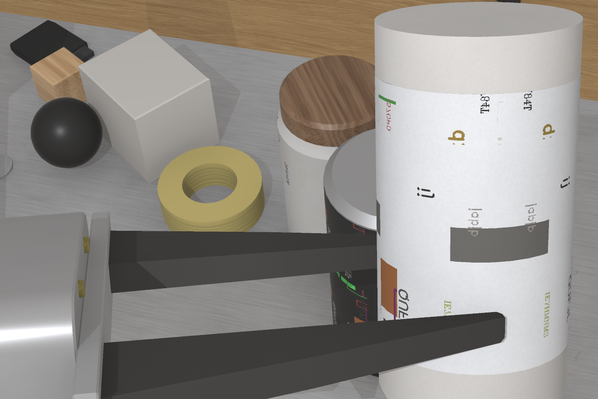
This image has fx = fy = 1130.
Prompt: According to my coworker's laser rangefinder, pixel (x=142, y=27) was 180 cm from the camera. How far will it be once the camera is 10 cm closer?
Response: It works out to 170 cm.

